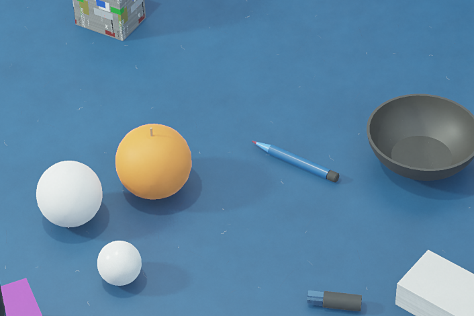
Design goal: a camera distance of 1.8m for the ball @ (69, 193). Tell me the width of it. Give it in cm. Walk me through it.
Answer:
Depth ≈ 133.7 cm
Edge pixels: (45, 217), (92, 170)
Size in pixels = sqrt((92 - 45)^2 + (217 - 170)^2) = 66 px
Focal length ≈ 1340 px
Real size = depth * size in pixels / focal length = 133.7 * 66 / 1340 = 6.6 cm
